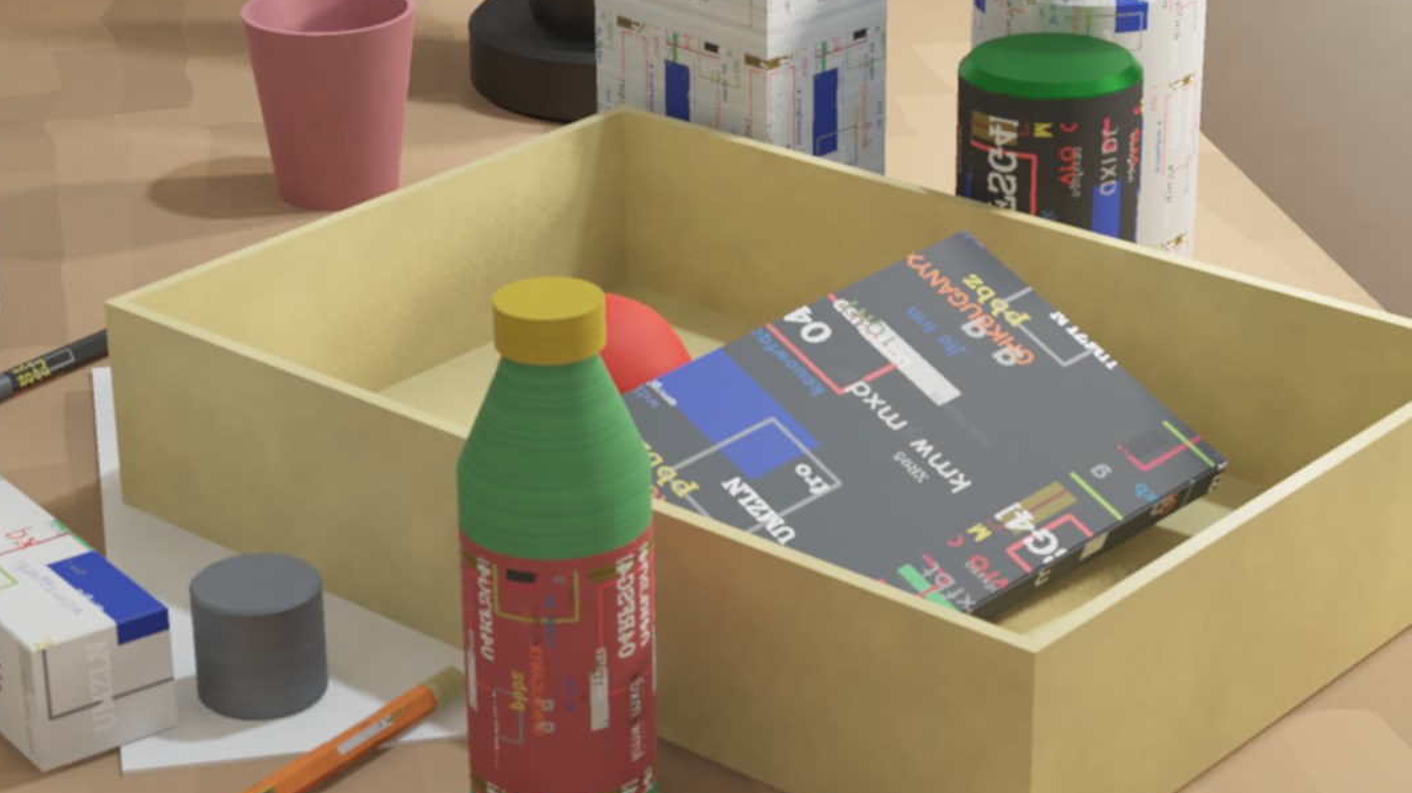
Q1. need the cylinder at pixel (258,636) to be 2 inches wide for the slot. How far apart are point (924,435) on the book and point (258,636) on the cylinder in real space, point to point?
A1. Straight-line distance, point (924,435) on the book to point (258,636) on the cylinder: 8.9 inches.

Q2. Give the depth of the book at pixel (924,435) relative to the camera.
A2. The depth of the book at pixel (924,435) is 40.9 inches.

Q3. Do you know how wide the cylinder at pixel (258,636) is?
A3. The span of the cylinder at pixel (258,636) from edge to edge is 1.6 inches.

